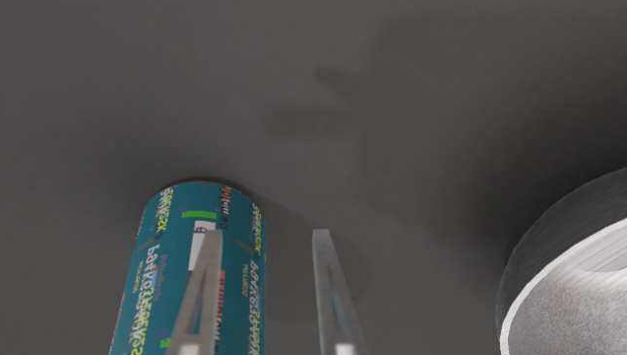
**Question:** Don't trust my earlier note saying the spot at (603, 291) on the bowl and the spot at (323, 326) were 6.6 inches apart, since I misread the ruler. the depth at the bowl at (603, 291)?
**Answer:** ~11.2 inches

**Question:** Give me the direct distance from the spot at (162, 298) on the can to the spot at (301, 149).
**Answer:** ~3.1 inches

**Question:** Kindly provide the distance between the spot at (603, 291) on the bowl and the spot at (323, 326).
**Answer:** ~8.8 inches

